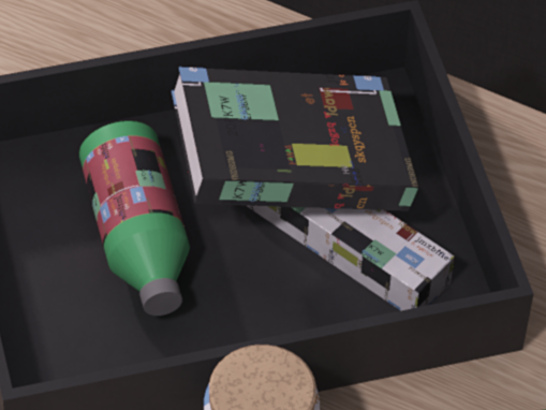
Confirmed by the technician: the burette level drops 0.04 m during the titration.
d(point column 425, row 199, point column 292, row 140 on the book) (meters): 0.15
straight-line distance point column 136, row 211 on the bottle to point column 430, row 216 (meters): 0.24
